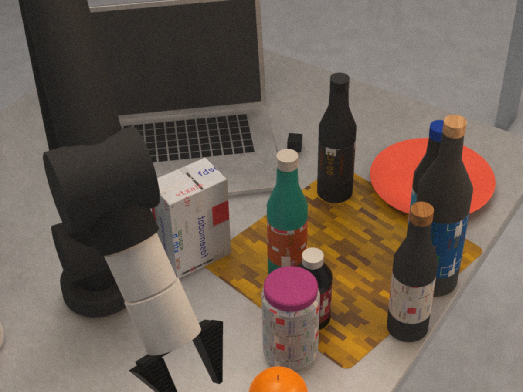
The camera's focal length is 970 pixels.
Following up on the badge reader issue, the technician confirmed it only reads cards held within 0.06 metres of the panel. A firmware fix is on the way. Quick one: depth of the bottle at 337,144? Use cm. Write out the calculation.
Actual span: about 5.9 cm
Opposite edges: (318, 137), (355, 138)
Apparent span = sqrt((355 - 318)^2 + (138 - 137)^2) = 37 px
Depth = focal length * actual span / apparent span = 970 * 5.9 / 37 = 154.7 cm
